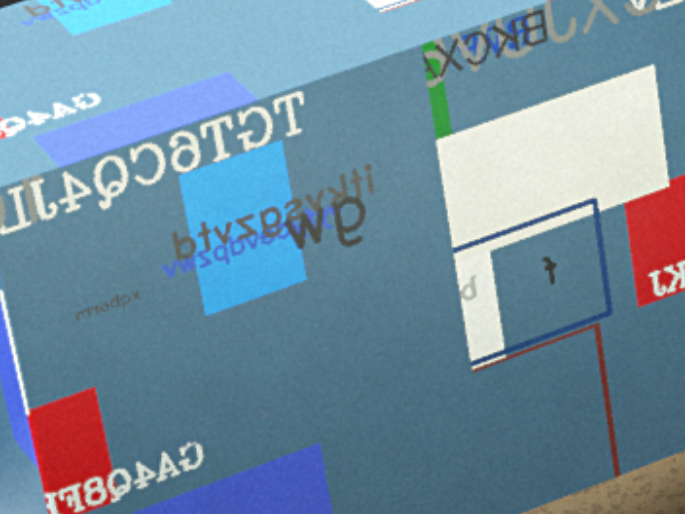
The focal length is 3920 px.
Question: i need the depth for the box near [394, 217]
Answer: 66.7 cm, roughly.

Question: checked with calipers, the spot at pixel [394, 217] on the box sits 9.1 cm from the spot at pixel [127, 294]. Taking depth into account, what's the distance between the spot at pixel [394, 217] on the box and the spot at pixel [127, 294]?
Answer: 9.1 cm, going by the figure you gave.

